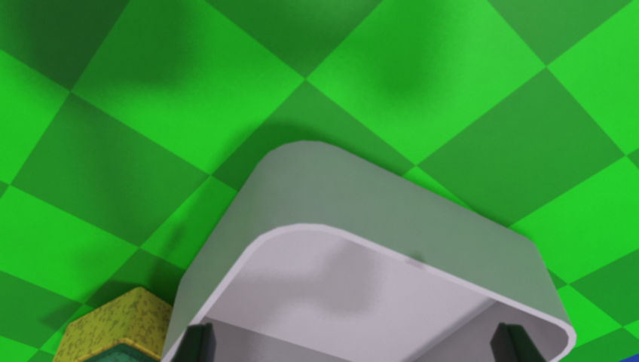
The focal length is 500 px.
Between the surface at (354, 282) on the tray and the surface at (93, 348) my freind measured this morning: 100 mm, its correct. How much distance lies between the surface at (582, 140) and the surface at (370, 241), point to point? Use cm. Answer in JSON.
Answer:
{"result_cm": 7.5}
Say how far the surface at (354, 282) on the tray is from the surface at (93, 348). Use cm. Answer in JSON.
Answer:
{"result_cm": 10}
